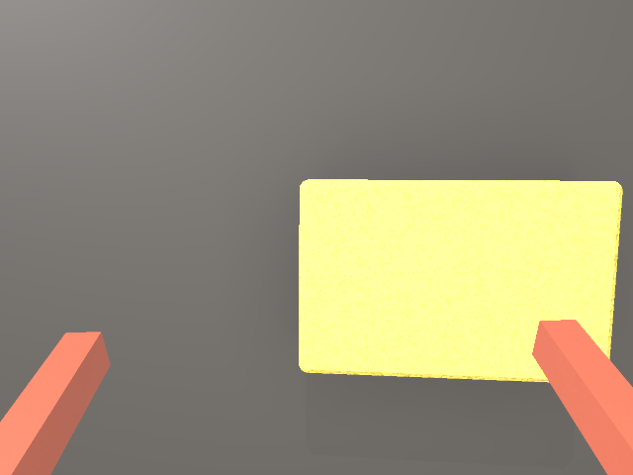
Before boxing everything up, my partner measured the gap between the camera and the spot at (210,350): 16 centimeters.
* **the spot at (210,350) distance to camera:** 16 centimeters.
